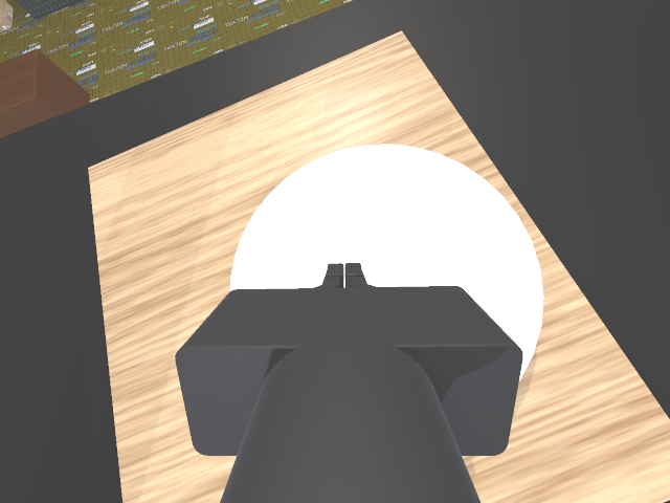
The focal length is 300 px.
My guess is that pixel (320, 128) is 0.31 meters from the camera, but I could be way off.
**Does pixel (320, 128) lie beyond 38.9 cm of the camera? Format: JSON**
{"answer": false}

